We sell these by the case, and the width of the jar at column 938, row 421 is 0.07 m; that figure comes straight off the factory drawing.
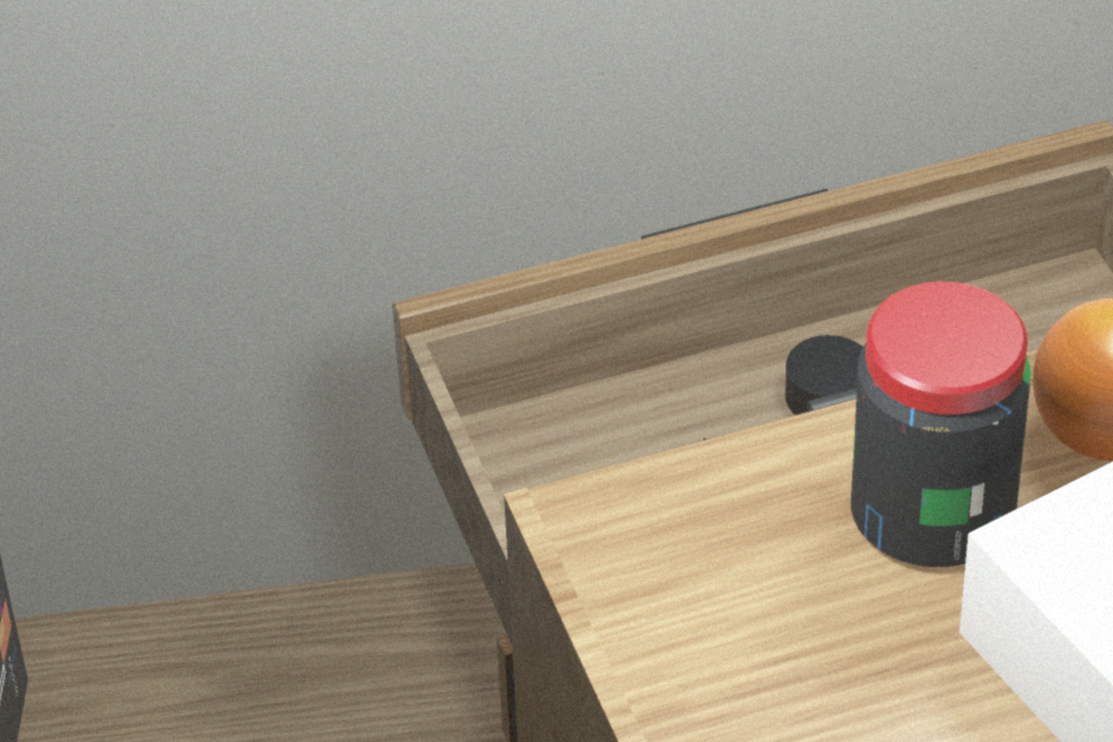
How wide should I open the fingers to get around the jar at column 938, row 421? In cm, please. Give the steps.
Actual span: about 7.0 cm (from the question)
Answer: 7.0 cm
